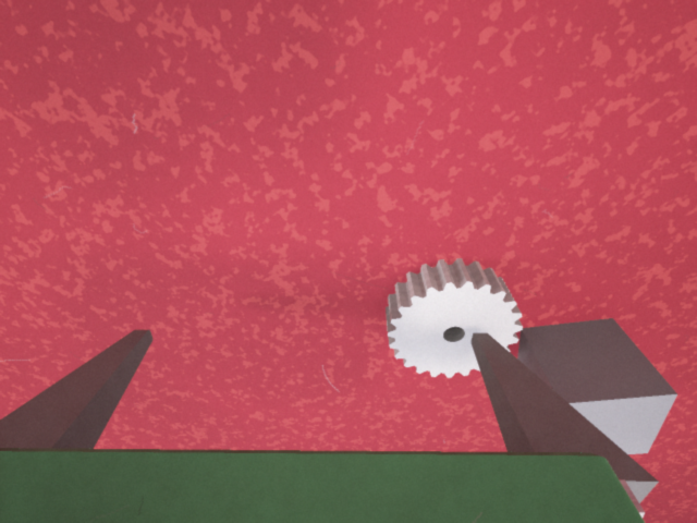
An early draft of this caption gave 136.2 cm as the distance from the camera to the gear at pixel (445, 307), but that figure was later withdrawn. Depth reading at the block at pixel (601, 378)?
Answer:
It's roughly 10 cm from the lens.
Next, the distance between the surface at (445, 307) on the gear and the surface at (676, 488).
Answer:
Looks like 18.1 cm.
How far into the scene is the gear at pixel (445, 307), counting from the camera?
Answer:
About 10.1 cm from the camera.
